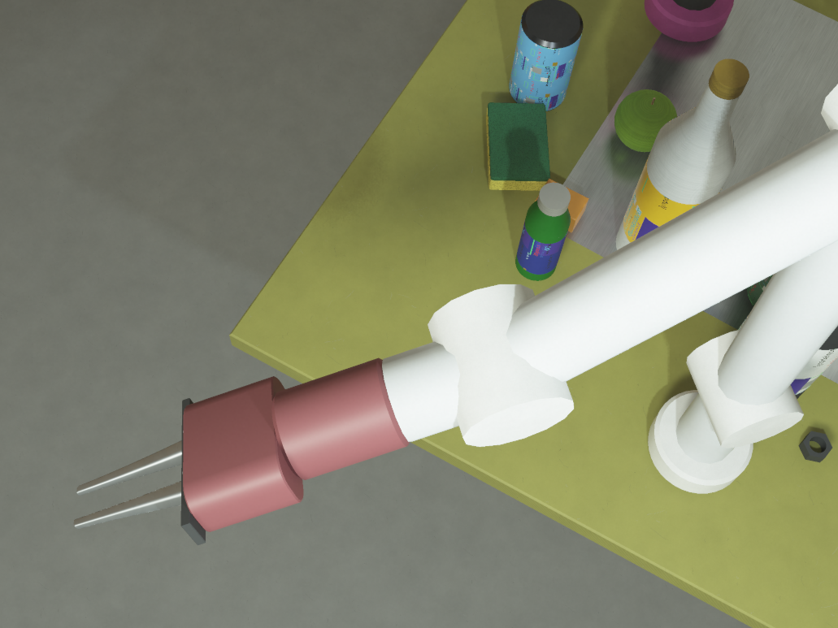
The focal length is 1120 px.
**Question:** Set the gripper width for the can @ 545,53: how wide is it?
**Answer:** Close to 63 mm.

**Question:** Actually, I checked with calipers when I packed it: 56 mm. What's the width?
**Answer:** 56 mm, going by the figure you gave.

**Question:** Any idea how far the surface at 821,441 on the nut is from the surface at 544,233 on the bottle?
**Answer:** 305 mm

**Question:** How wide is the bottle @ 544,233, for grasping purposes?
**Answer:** 37 mm

